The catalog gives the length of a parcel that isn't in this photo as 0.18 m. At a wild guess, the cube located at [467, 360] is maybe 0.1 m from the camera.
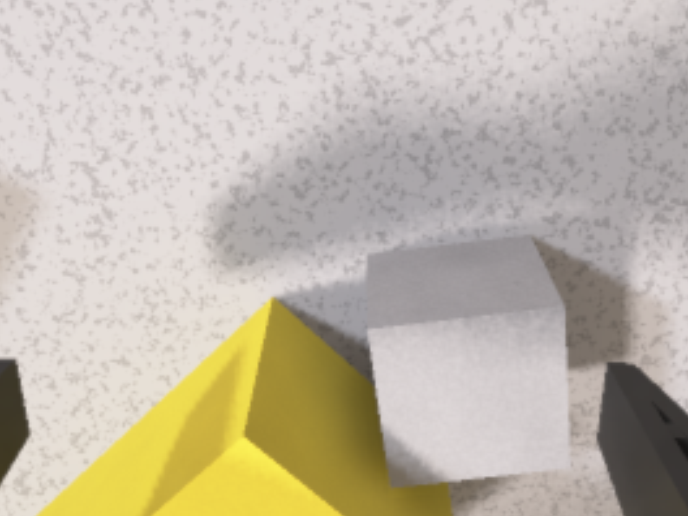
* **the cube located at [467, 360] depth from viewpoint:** 0.139 m
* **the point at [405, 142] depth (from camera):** 0.157 m
